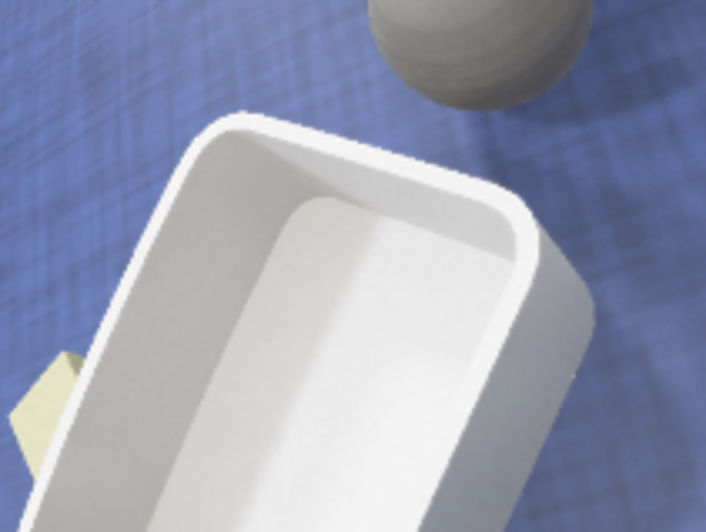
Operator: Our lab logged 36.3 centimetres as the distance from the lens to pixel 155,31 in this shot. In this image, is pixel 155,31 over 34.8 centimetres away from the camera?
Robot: Yes.
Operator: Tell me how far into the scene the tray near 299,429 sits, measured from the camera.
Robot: ~25.8 centimetres.
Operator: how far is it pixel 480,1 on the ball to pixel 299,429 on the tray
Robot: ~13.3 centimetres.
